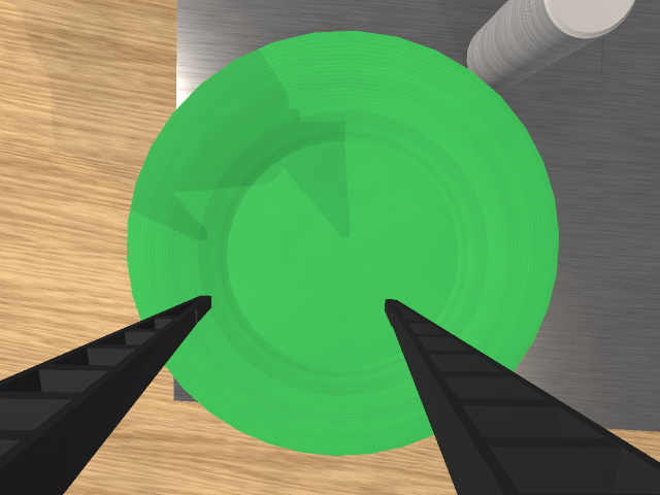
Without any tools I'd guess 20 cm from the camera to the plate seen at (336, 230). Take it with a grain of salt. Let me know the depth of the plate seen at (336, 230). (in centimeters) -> Its depth is about 17.8 cm.
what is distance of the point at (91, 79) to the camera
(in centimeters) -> I'd say 17 cm.
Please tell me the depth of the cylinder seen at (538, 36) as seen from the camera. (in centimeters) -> It's roughly 12 cm from the lens.
